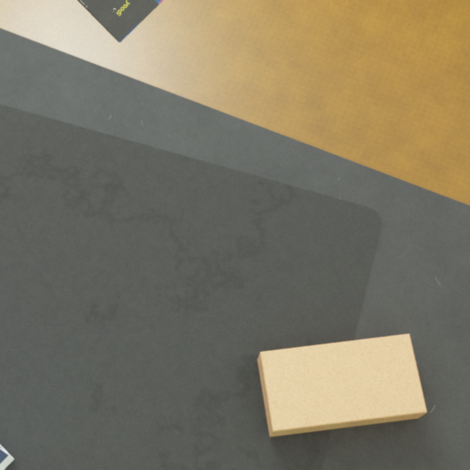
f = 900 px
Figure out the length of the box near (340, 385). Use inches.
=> 4.7 in
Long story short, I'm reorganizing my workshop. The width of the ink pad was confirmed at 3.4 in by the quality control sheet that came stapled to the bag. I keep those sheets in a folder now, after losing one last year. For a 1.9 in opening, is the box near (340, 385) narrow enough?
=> No
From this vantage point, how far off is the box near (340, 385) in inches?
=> 27 in
